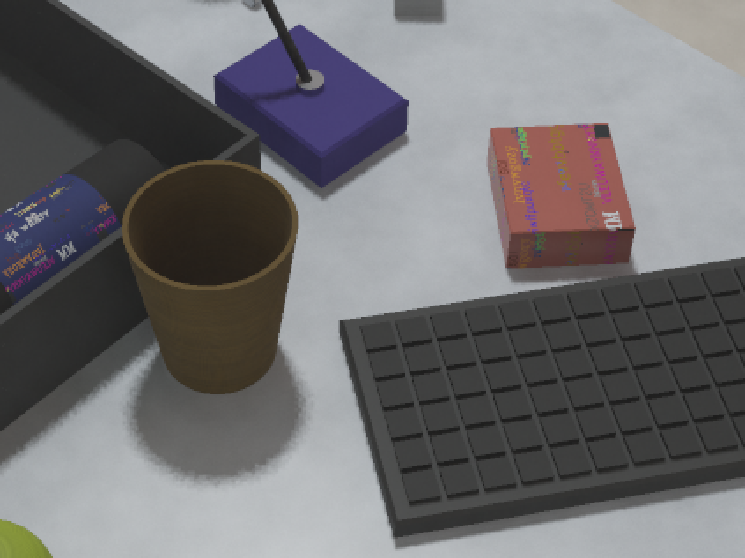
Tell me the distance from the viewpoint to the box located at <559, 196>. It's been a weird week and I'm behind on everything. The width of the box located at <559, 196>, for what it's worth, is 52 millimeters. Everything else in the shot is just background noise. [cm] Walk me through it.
Real size = 5.2 cm (your figure)
Edges: (493, 198), (625, 192)
Size in the image = sqrt((625 - 493)^2 + (198 - 192)^2) = 132 px
Focal length: about 1660 px
Depth = focal length * real size / size in the image = 1660 * 5.2 / 132 = 65.4 cm
